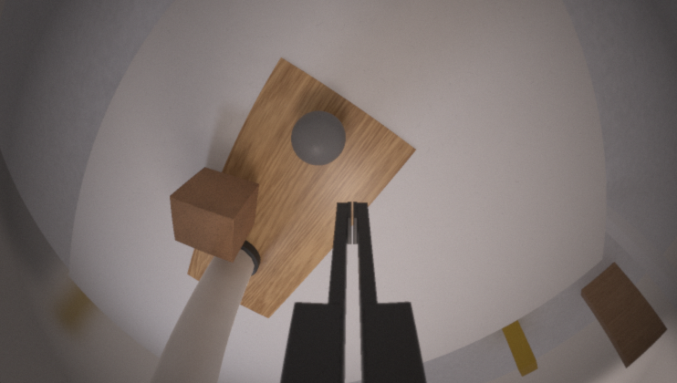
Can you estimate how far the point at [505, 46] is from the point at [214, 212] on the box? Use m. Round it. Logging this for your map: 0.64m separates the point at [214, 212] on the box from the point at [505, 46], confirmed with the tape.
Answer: 0.64
